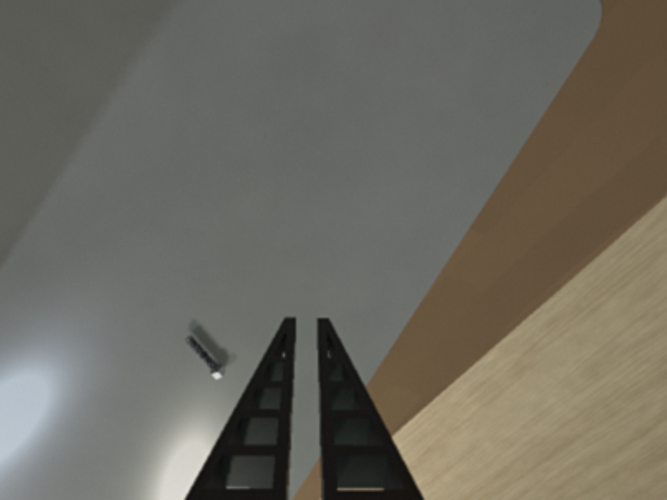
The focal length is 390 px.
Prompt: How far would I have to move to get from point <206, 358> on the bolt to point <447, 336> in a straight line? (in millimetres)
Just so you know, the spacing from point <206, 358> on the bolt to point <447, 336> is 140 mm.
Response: 140 mm

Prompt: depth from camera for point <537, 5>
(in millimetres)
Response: approx. 164 mm

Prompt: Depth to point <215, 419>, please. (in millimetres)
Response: approx. 245 mm

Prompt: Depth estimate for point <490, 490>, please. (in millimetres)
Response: approx. 1059 mm

